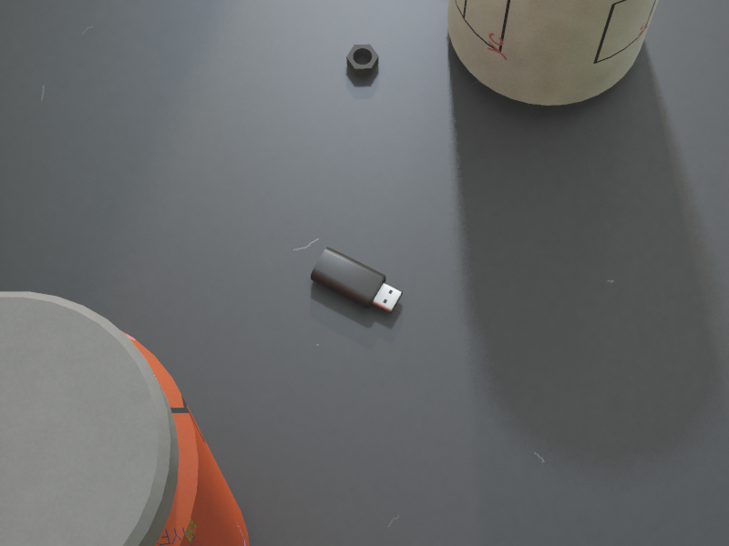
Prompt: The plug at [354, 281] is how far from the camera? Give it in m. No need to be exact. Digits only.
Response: 0.39

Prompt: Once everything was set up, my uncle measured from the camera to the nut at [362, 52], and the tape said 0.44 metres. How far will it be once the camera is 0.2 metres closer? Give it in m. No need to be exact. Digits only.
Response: 0.24

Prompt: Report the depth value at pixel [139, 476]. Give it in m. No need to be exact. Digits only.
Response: 0.24

